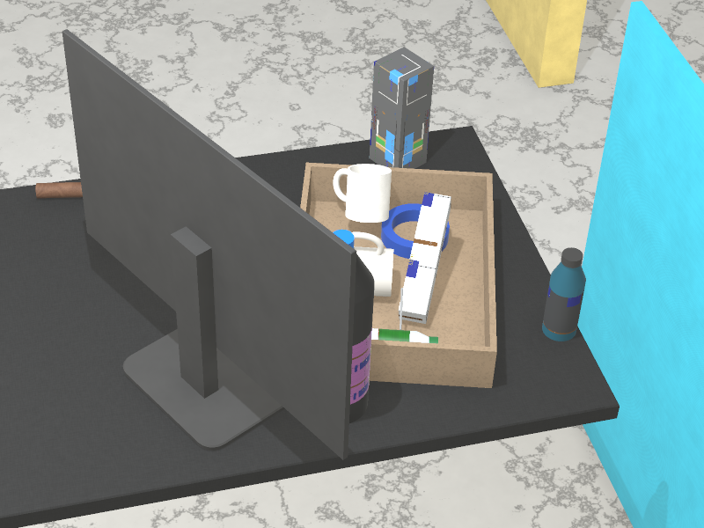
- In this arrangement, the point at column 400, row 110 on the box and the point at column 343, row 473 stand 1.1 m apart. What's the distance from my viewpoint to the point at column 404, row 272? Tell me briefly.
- Depth: 2.81 m.
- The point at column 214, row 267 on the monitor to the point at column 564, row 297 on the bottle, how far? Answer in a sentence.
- I get 0.67 m.
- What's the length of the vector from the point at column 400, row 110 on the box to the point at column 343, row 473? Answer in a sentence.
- I get 1.1 m.
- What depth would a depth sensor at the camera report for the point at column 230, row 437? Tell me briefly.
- 2.48 m from the camera.
